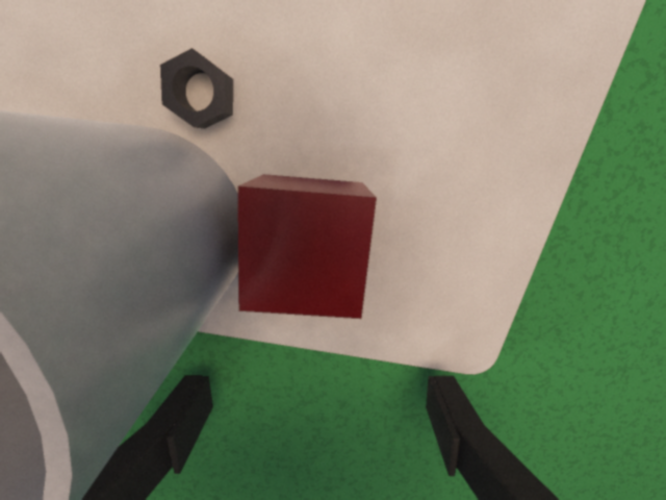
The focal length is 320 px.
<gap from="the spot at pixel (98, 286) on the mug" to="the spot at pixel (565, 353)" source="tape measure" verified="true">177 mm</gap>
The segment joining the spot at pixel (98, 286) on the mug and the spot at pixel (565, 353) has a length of 177 mm.
